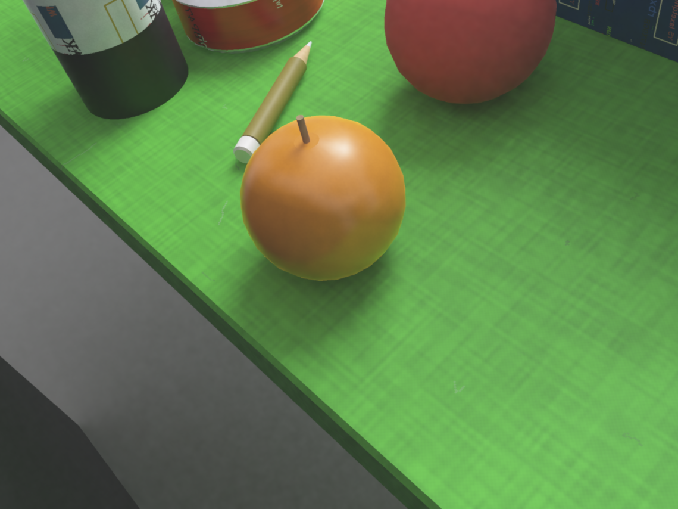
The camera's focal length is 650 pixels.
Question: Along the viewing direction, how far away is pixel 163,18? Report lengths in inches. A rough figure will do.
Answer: Around 13 inches

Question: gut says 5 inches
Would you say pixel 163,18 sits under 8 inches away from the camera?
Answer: No

